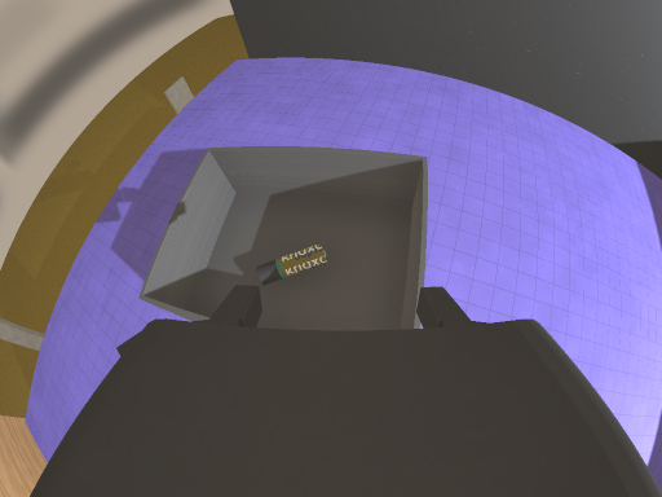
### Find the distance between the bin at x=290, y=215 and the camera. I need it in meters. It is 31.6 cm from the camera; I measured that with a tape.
0.316 m

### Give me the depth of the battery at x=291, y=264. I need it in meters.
roughly 0.266 m

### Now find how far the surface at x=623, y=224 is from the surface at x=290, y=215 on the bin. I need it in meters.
roughly 0.519 m

